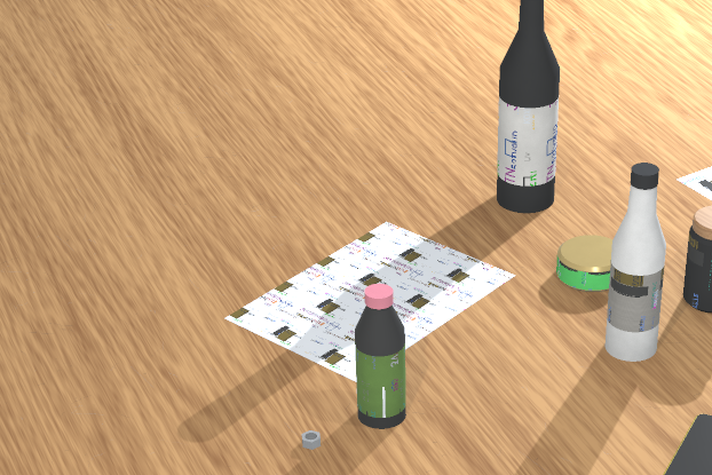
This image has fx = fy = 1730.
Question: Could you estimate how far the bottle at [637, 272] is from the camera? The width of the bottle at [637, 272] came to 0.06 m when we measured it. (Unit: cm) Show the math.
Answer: Physical span: about 6.0 cm (given)
Edges: (612, 259), (664, 264)
Apparent span = sqrt((664 - 612)^2 + (264 - 259)^2) = 52 px
Depth = focal length * physical span / apparent span = 1730 * 6.0 / 52 = 199.6 cm
